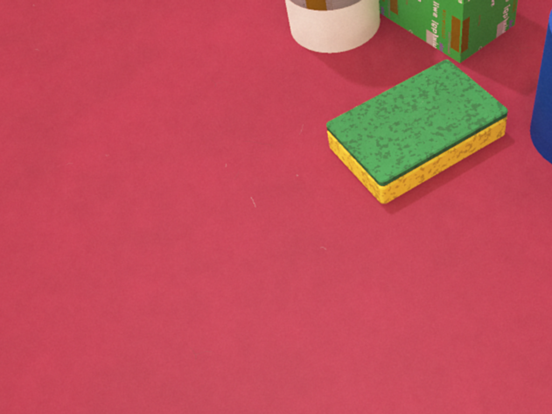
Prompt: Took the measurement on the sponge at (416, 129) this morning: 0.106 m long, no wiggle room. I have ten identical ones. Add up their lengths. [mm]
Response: 1060mm

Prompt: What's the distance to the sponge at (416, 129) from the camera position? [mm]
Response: About 458mm

